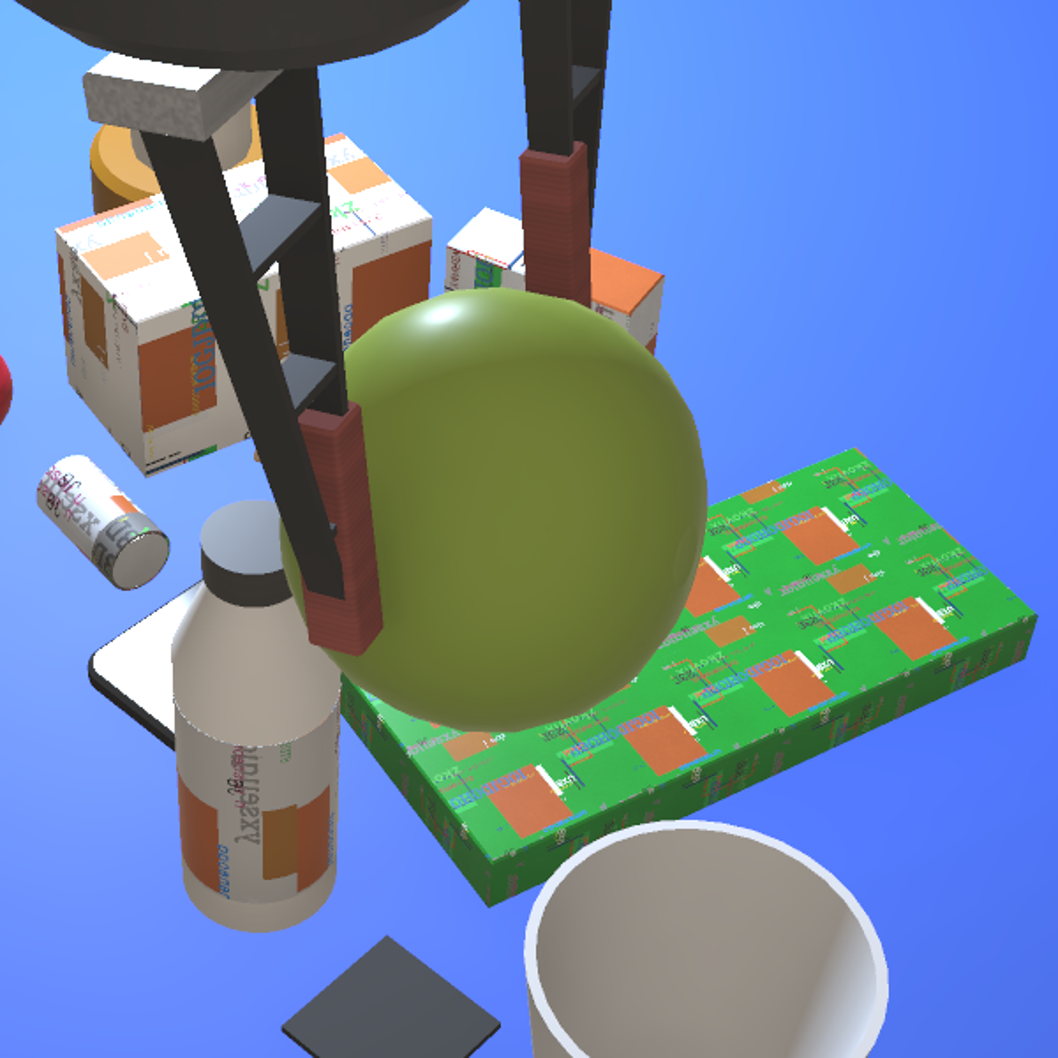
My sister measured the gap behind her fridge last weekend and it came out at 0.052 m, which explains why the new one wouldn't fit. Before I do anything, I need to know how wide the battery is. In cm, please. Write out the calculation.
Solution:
Distance from the camera ~ 84.1 cm
Edge pixels: (78, 546), (127, 498)
Apparent size = sqrt((127 - 78)**2 + (546 - 498)**2) = 69 px
Focal length ~ 2360 px
Physical size = distance from the camera * apparent size / focal length = 84.1 * 69 / 2360 = 2.5 cm
